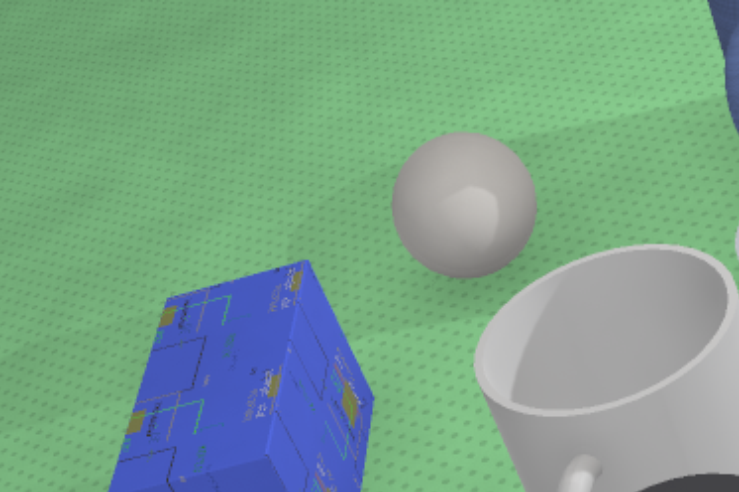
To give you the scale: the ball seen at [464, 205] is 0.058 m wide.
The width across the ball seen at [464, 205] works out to 0.058 m.
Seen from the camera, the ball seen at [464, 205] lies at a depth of 0.761 m.
